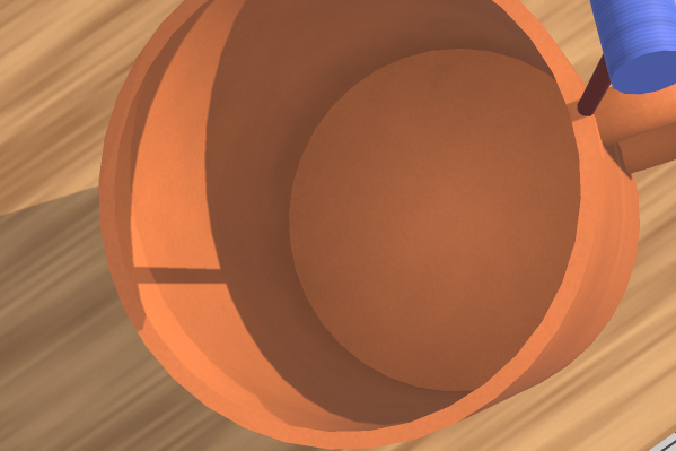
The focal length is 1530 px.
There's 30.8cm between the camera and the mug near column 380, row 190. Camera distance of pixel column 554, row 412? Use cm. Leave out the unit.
34.5
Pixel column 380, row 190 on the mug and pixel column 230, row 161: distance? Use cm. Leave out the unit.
4.4
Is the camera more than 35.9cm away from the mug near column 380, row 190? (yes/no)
No.
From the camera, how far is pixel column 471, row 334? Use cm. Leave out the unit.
30.2
